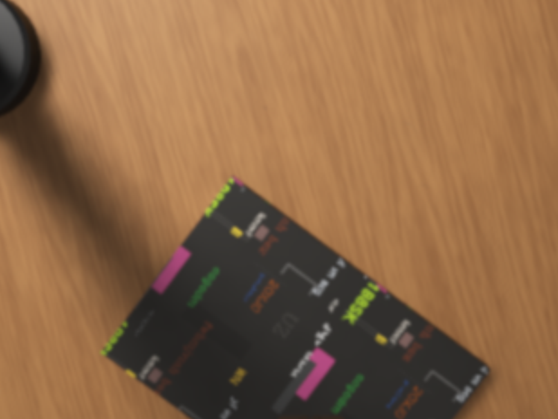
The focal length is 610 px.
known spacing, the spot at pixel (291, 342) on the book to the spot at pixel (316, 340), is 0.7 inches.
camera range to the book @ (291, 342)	17.4 inches.
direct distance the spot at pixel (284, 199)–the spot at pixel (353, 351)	4.6 inches.
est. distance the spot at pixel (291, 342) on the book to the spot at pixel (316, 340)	0.7 inches.
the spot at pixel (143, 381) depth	17.7 inches.
